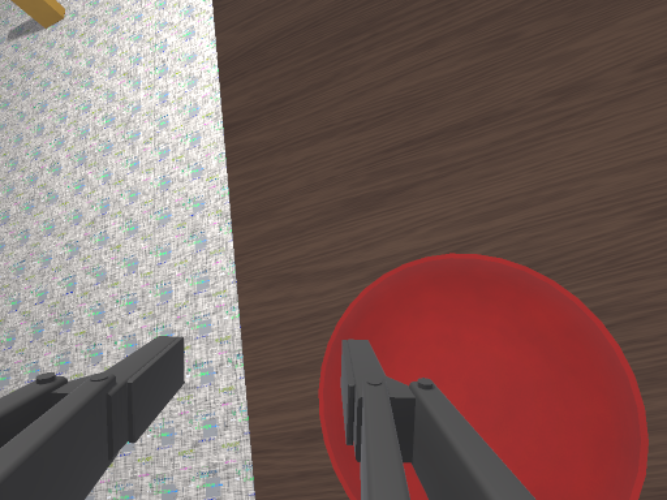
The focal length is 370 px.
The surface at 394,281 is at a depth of 24.7 cm.
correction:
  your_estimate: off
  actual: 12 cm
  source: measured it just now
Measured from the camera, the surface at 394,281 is 12 cm away.
